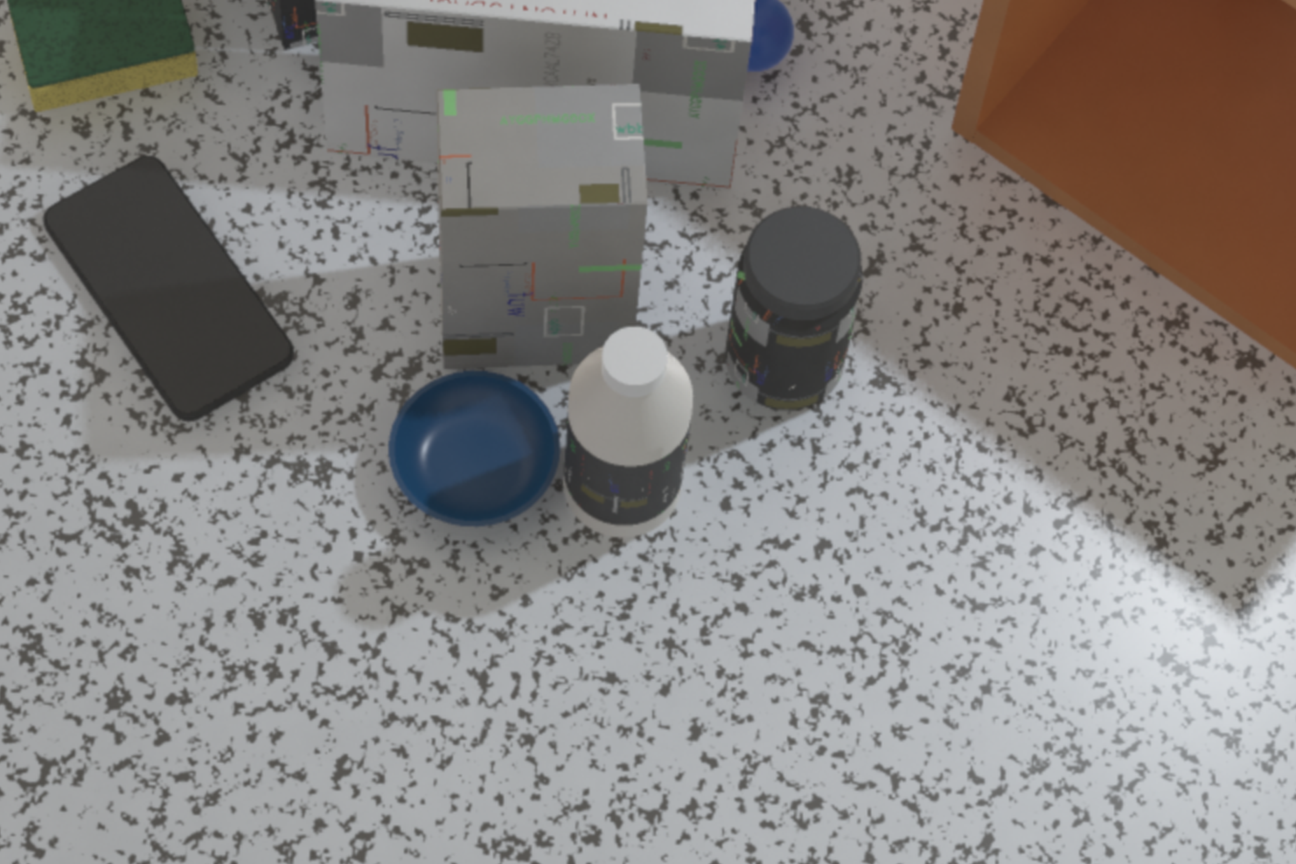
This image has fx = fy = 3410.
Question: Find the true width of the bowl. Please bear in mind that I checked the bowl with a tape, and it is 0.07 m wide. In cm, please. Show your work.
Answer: Real size: about 7.0 cm (your figure)
No estimate is needed, so the answer is 7.0 cm.
